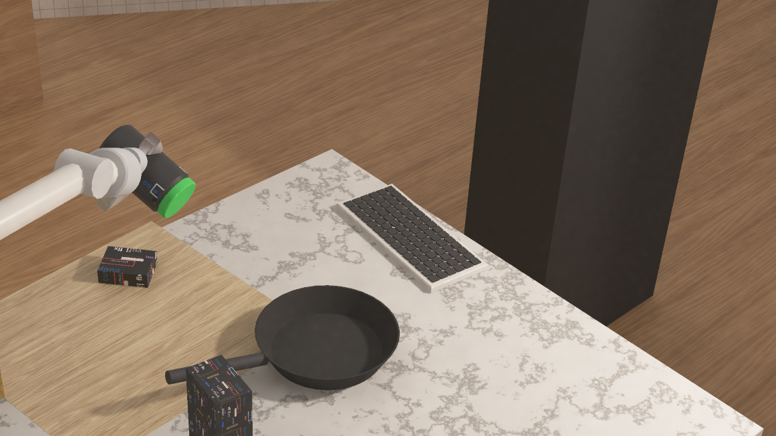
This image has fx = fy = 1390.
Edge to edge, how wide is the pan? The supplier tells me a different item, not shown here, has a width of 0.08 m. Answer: ~0.23 m
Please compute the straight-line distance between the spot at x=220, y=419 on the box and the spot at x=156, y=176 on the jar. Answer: ~0.41 m
